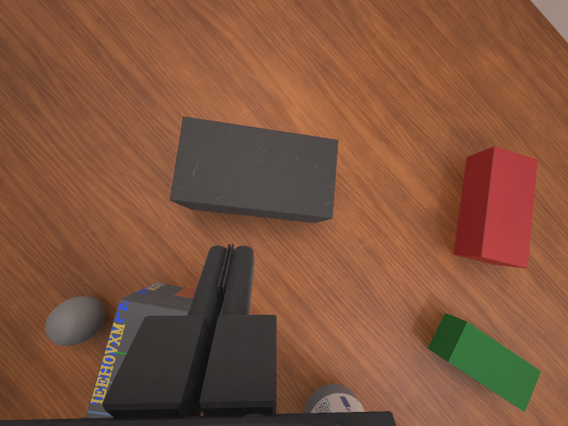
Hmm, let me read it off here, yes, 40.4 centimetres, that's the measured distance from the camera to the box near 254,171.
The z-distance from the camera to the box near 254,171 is 40.4 centimetres.
